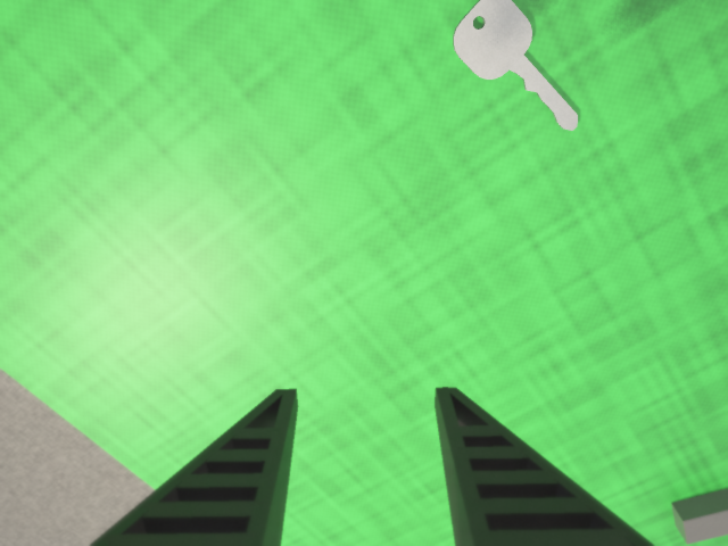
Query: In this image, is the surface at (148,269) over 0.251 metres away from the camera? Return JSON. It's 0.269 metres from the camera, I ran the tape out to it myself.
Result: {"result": true}
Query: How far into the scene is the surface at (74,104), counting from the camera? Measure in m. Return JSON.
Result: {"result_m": 0.232}
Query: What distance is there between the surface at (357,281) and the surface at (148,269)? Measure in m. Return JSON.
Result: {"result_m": 0.108}
